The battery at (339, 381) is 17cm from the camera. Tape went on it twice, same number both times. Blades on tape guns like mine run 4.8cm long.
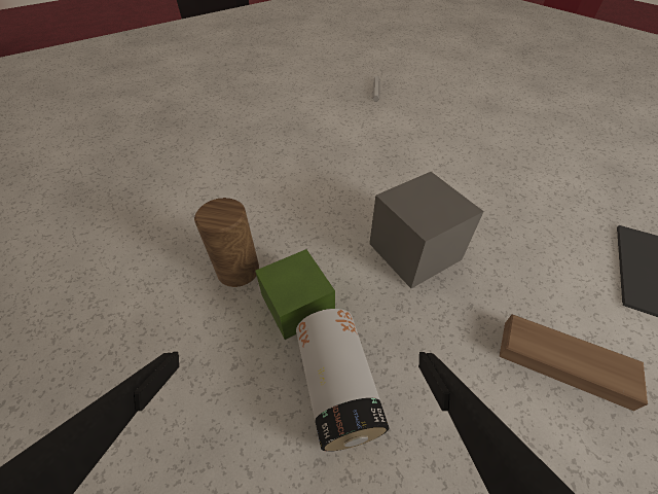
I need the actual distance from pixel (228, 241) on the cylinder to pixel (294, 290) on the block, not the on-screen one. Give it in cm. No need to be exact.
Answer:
I get 5cm.
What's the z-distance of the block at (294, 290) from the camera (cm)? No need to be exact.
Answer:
The camera is 21cm from the block at (294, 290).
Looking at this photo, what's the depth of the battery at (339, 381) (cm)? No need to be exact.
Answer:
That's given as 17cm.
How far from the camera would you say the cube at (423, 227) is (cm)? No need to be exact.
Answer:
The camera is 22cm from the cube at (423, 227).
